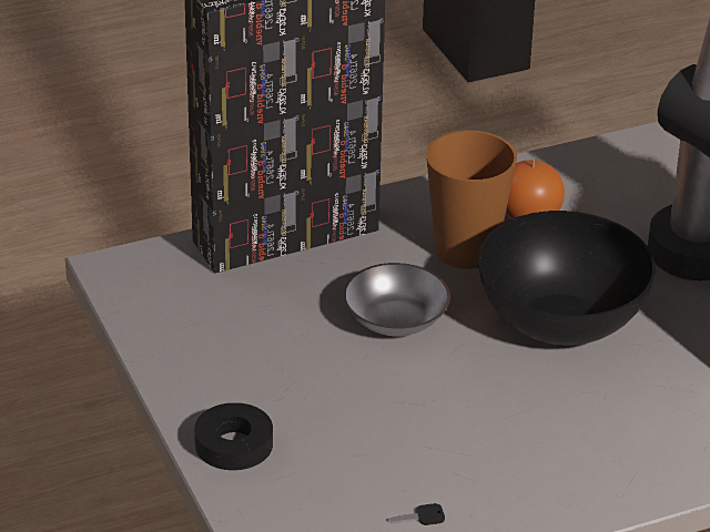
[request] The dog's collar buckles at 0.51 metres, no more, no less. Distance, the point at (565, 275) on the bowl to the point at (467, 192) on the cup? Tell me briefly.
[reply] That's roughly 0.13 metres.
